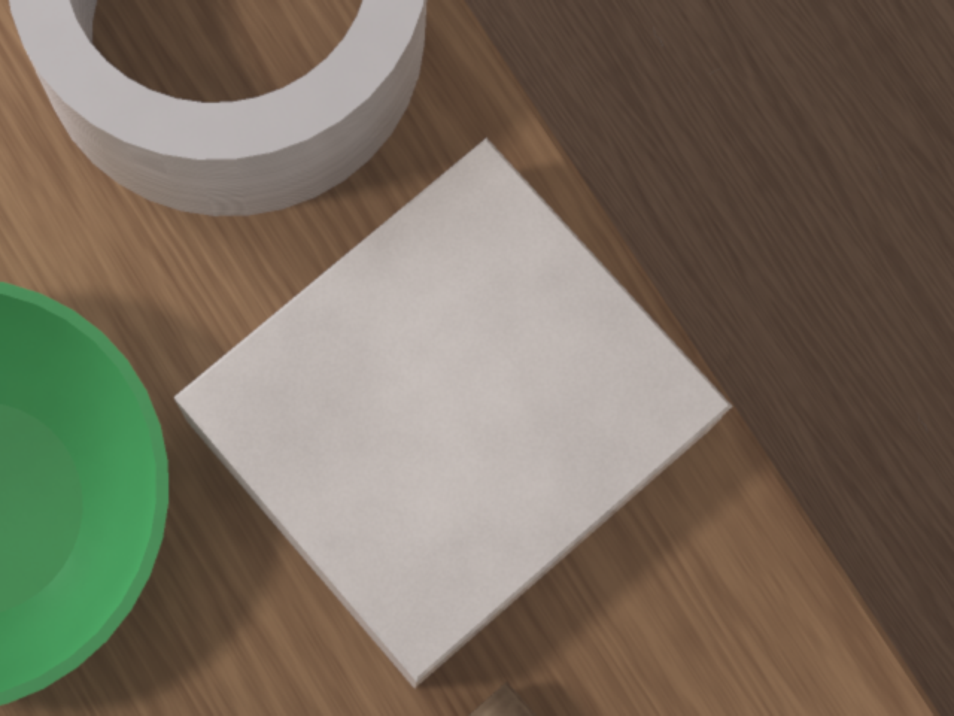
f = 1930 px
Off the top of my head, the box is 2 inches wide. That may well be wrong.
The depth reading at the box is 18 inches.
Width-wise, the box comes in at 4 inches.
